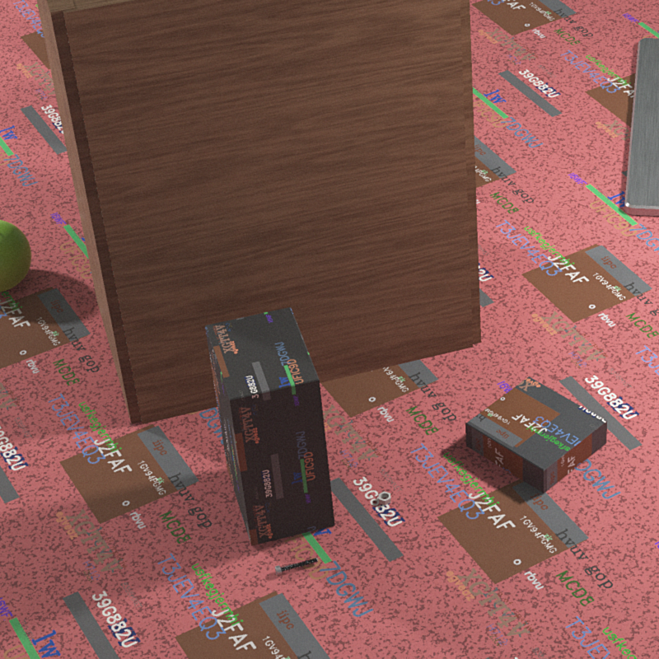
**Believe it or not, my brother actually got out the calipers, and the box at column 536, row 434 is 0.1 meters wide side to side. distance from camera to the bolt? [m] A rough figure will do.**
Approximately 1.6 meters.

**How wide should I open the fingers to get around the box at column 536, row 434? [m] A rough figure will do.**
0.1 meters.

